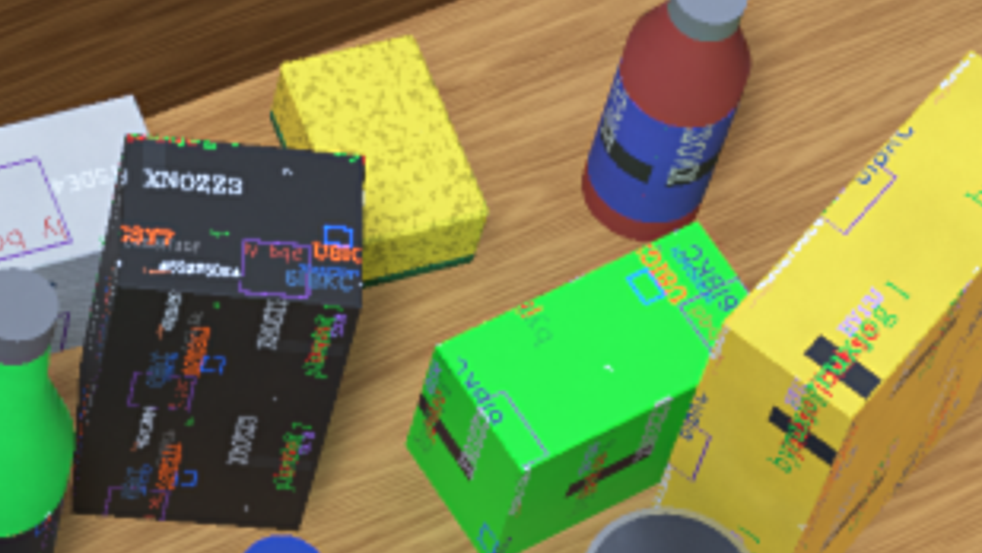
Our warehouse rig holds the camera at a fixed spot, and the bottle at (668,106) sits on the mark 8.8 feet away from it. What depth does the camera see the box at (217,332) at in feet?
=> 8.1 feet
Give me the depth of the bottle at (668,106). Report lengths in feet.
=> 8.8 feet
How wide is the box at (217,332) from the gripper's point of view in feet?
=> 0.4 feet
